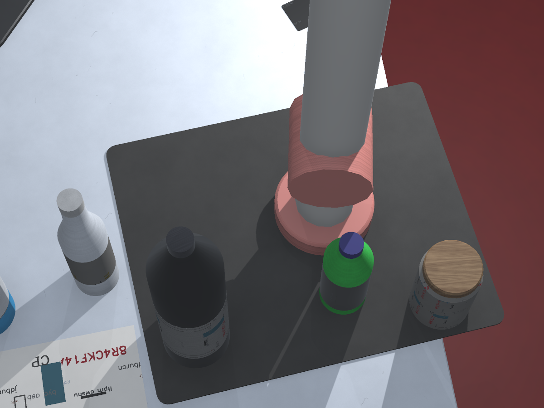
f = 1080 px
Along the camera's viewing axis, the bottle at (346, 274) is 4.3ft out.
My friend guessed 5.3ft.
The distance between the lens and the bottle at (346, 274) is 4.3ft.
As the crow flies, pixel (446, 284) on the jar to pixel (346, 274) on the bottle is 0.4ft.
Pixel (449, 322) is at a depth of 4.6ft.
